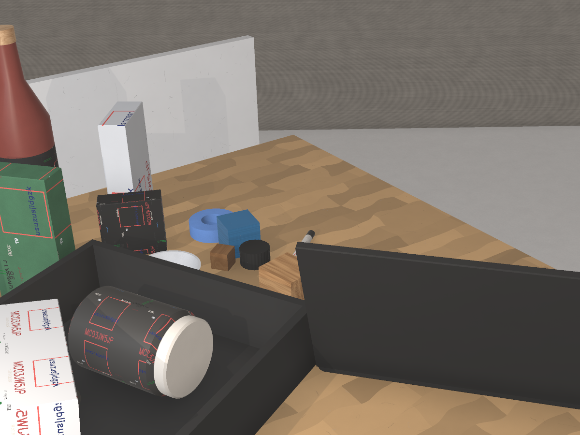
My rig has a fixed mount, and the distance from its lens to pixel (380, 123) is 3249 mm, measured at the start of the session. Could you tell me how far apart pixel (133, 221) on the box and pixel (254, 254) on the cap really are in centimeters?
13.6

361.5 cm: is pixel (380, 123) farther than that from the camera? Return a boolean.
False

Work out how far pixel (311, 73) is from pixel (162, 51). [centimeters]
57.9

